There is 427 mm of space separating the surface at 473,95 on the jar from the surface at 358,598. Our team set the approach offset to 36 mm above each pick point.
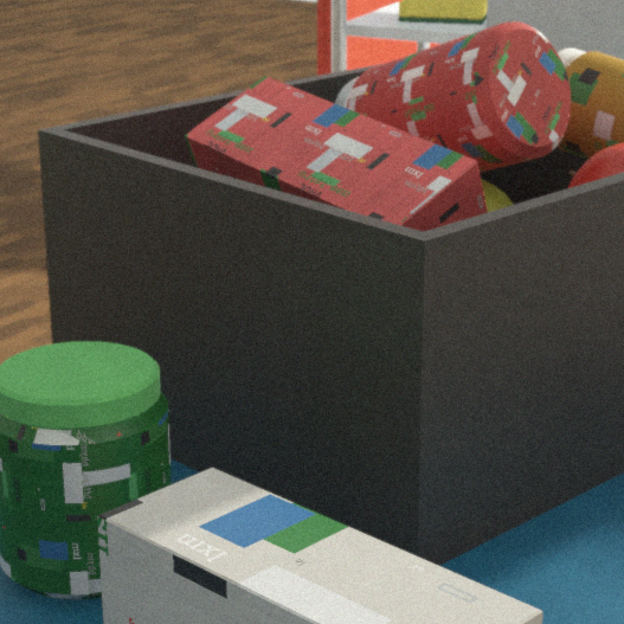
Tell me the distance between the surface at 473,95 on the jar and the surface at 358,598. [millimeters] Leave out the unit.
427
